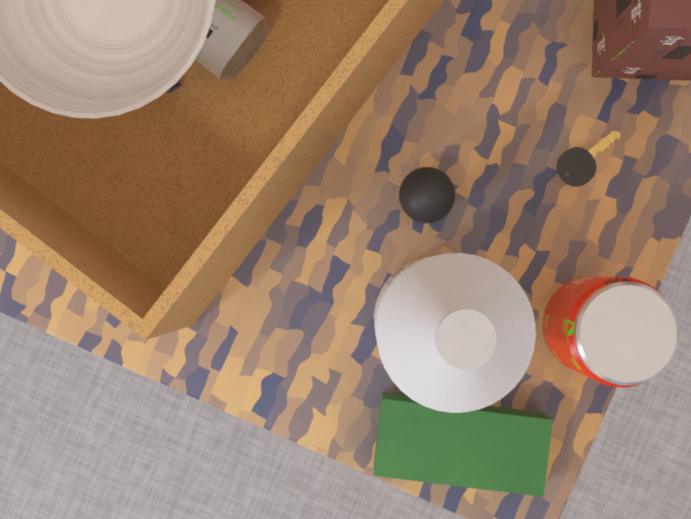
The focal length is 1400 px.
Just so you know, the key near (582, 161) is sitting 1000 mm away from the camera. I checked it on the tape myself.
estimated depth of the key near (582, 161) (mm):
1000
